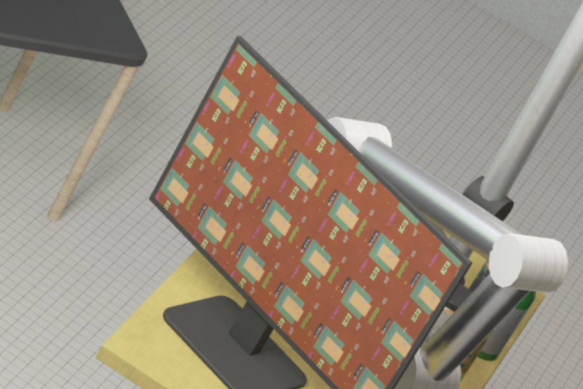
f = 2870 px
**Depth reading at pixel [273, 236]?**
14.9 ft

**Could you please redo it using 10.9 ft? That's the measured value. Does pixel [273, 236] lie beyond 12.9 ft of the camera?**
no

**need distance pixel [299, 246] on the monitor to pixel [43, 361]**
3.5 ft

